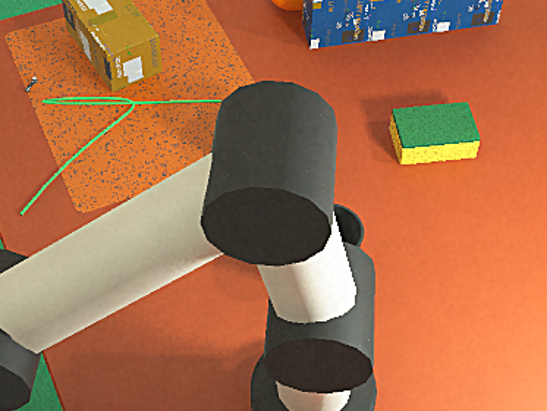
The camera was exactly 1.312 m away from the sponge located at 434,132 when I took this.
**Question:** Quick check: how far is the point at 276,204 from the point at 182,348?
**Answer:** Straight line: 0.428 m.

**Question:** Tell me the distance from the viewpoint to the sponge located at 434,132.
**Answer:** 1.312 m, as you mentioned.

